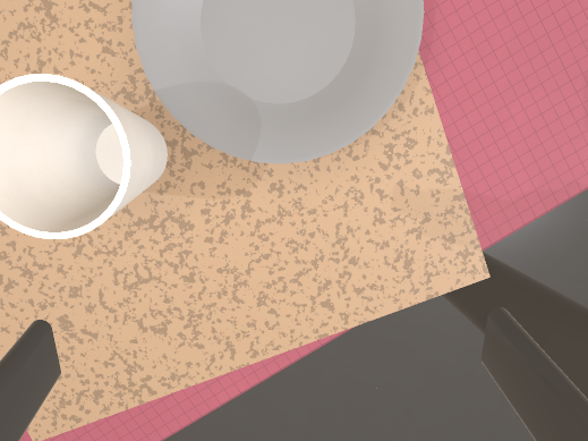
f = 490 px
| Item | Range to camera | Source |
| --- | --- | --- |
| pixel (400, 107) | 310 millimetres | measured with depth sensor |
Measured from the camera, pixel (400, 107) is 310 millimetres away.
